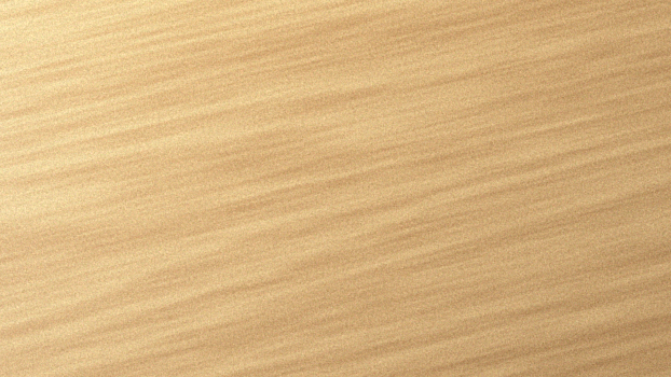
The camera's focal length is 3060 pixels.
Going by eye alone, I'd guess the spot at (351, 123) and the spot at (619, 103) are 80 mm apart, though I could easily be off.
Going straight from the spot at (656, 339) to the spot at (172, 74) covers 134 mm.
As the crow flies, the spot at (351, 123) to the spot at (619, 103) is 64 mm.
